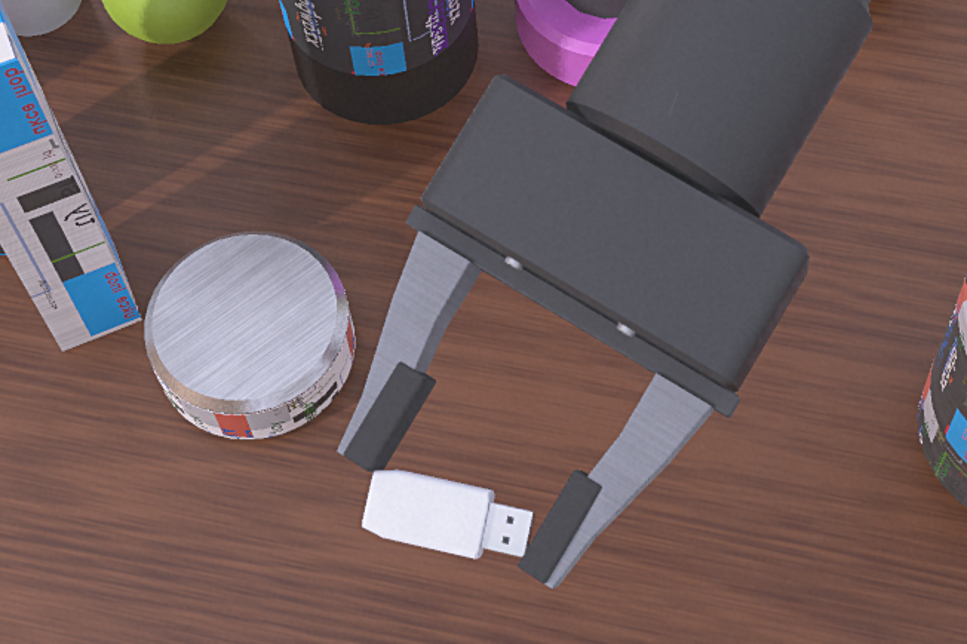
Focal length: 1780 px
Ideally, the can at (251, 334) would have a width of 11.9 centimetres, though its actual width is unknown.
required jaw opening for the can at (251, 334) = 8.3 centimetres
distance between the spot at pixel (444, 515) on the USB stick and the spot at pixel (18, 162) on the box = 26.6 centimetres
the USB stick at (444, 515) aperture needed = 1.8 centimetres
